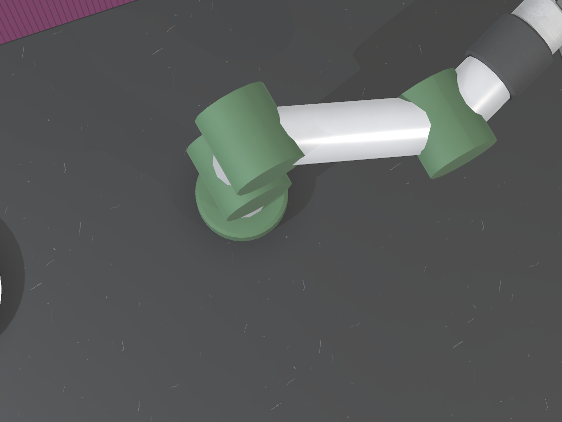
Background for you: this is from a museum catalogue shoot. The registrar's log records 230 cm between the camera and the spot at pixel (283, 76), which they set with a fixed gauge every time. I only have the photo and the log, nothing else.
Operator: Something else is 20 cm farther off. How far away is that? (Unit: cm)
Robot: That would be 250 cm.
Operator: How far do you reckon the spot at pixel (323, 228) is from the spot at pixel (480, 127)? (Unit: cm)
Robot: It comes to 29 cm.
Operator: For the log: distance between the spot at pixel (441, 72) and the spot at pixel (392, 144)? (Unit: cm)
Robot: It comes to 8 cm.
